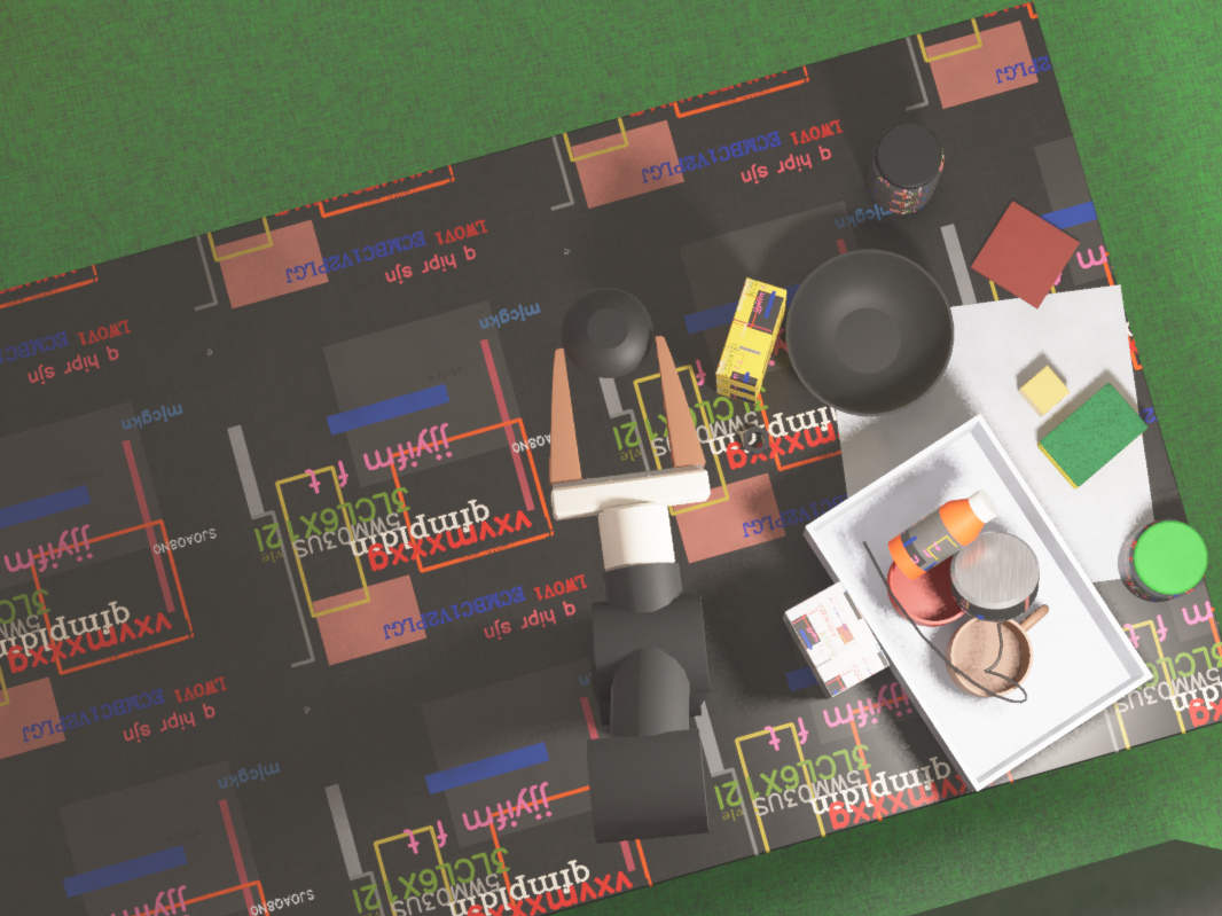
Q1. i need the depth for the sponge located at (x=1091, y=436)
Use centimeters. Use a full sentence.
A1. The distance from the camera to the sponge located at (x=1091, y=436) is 315 centimeters.

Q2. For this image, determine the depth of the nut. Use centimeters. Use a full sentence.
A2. The range from the camera to the nut is 318 centimeters.

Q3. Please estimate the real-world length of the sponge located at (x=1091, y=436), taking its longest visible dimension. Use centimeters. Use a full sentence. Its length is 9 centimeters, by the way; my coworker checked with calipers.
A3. The overall length of the sponge located at (x=1091, y=436) works out to 9 centimeters.

